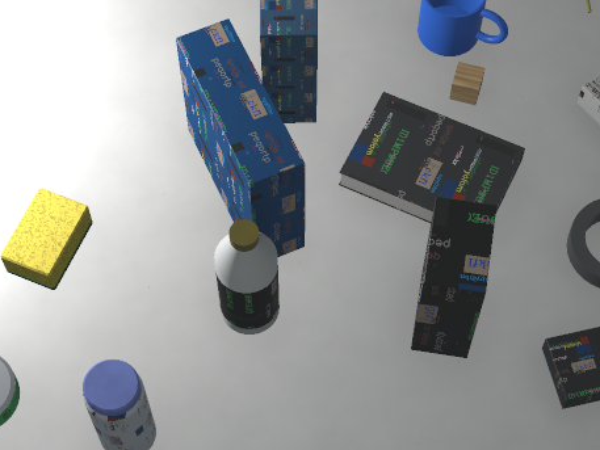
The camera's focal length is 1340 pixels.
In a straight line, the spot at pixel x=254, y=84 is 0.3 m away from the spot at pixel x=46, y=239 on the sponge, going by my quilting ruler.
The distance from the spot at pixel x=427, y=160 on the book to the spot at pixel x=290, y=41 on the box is 0.22 m.
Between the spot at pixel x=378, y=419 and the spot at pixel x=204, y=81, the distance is 0.41 m.
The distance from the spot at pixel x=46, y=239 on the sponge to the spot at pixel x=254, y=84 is 0.3 m.
